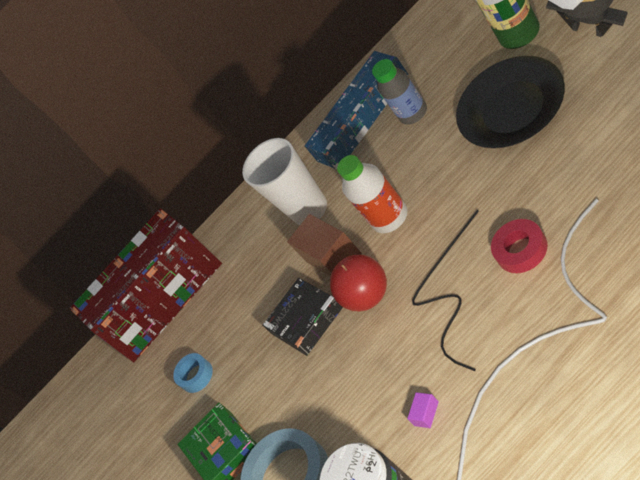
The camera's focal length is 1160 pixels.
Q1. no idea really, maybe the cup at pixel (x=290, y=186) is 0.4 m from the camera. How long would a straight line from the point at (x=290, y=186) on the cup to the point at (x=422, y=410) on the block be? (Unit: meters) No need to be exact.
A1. 0.4 m

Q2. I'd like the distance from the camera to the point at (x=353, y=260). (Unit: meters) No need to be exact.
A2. 1.4 m

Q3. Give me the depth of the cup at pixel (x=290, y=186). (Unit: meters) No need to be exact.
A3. 1.5 m

